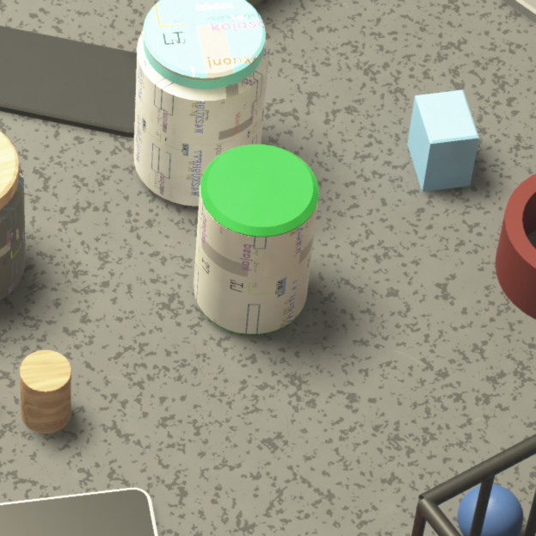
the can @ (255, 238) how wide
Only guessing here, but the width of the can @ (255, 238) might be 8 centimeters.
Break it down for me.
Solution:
Distance ≈ 166.2 cm
Edge pixels: (197, 235), (312, 243)
Size in the image = √((312 - 197)² + (243 - 235)²) = 115 px
Focal length ≈ 2650 px
Physical size = distance × size in the image / focal length = 166.2 × 115 / 2650 = 7.2 cm
